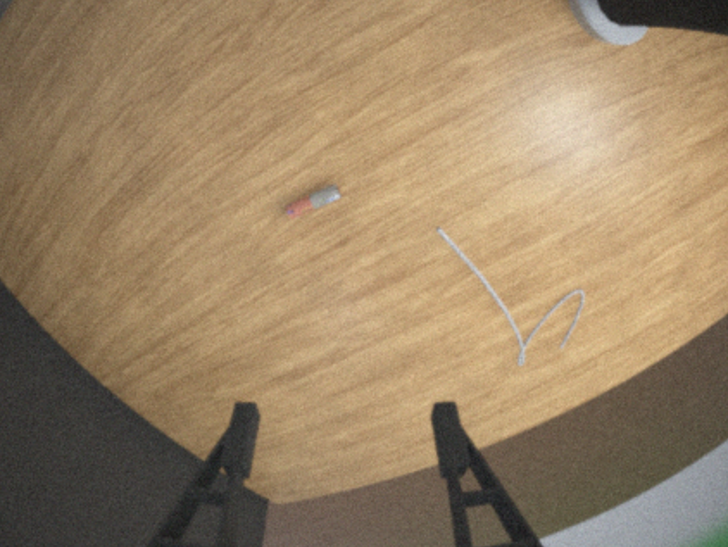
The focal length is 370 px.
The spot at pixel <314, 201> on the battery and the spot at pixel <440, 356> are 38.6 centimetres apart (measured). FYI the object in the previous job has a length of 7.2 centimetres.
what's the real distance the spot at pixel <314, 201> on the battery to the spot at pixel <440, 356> 38.6 centimetres
